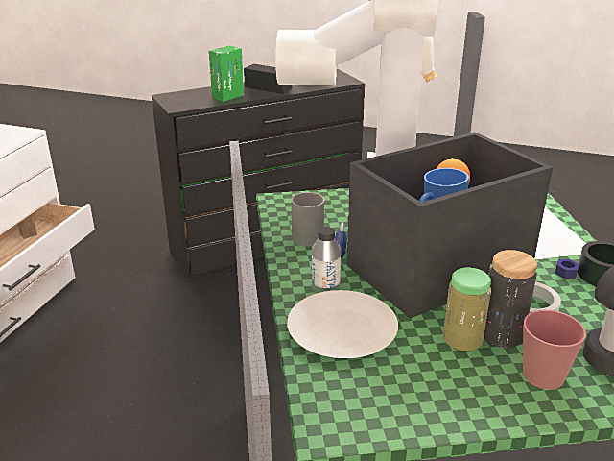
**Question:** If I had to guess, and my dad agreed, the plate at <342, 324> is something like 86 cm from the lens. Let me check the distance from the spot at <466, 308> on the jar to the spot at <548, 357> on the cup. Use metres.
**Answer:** I'd say 0.139m.

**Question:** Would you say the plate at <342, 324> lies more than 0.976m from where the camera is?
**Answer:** Yep.

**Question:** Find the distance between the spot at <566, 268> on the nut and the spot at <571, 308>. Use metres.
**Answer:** I get 0.105m.

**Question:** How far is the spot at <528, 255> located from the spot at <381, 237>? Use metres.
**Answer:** Somewhere around 0.252m.

